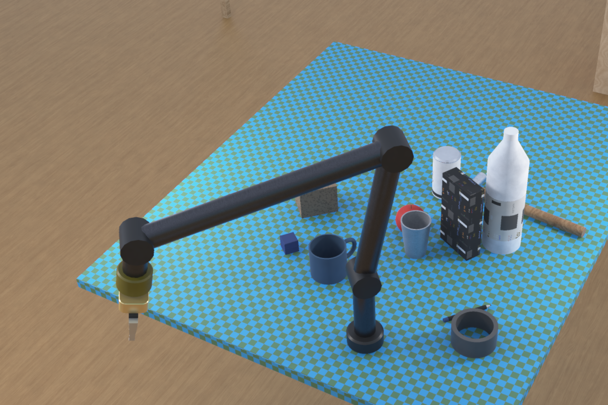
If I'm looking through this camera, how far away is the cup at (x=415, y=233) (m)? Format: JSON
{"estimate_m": 2.07}

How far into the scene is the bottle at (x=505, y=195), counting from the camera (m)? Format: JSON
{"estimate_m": 2.02}

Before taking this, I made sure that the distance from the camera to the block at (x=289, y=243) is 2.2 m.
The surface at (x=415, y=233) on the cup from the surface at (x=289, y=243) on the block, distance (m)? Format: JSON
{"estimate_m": 0.3}

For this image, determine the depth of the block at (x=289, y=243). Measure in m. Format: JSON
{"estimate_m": 2.2}

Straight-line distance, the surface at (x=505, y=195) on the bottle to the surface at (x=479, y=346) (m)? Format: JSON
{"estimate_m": 0.36}

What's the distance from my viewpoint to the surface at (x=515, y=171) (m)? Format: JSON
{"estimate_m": 2.02}

